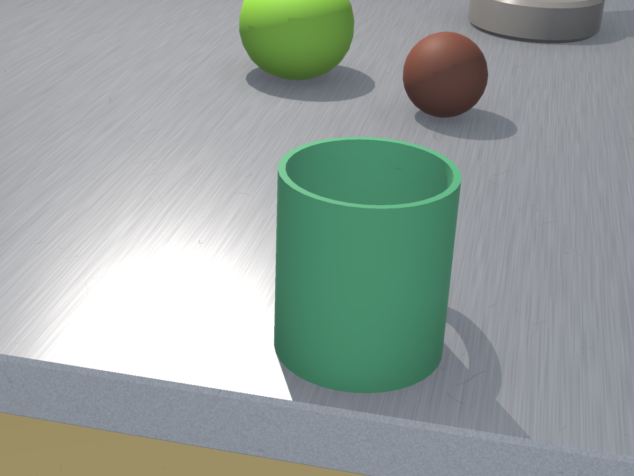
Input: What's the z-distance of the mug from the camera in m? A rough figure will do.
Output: 0.38 m
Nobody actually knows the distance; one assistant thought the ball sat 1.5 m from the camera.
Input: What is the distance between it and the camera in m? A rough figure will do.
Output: 0.66 m
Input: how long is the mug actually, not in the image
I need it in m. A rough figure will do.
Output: 0.11 m
